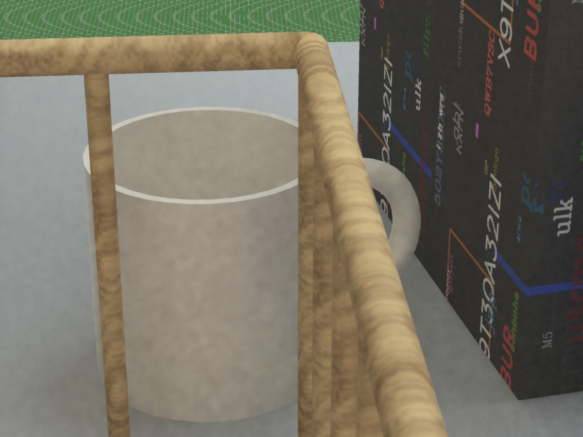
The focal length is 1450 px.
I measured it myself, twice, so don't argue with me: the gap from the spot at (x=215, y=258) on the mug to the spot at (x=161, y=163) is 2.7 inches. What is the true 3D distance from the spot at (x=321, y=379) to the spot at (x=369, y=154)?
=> about 9.4 inches
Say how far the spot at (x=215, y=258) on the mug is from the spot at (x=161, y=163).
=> 2.7 inches
